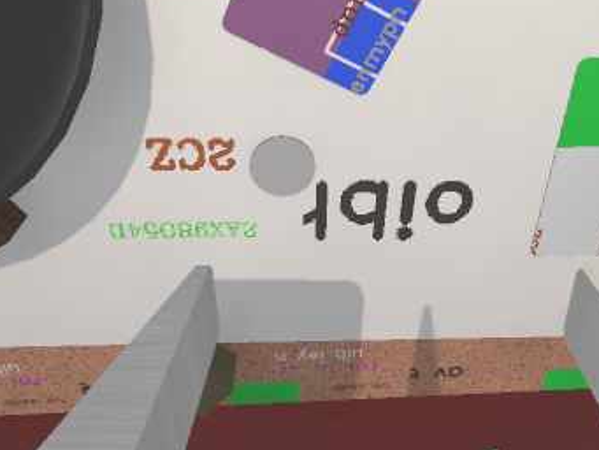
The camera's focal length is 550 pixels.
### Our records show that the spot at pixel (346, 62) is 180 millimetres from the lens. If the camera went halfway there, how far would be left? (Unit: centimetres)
9

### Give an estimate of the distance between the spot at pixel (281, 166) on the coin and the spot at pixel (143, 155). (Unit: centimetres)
5

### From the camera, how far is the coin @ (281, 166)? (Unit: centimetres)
20.1

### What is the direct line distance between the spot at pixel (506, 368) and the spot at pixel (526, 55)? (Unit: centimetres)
16.1

